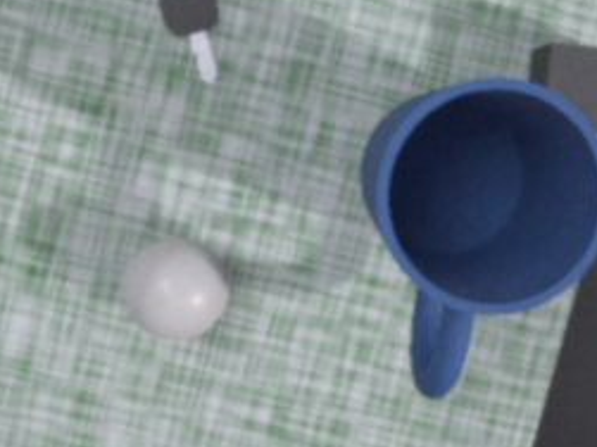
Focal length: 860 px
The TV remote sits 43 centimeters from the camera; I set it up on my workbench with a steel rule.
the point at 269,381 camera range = 34 centimeters.
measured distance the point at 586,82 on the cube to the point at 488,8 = 5 centimeters.
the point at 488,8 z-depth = 32 centimeters.
